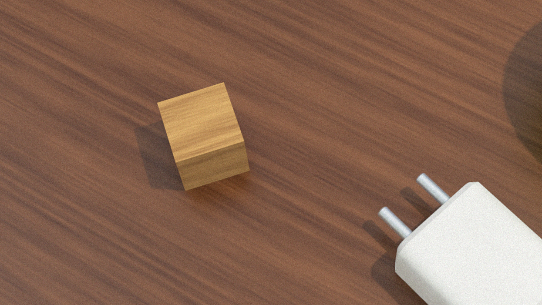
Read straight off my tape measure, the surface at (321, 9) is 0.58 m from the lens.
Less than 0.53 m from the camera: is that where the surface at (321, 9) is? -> no
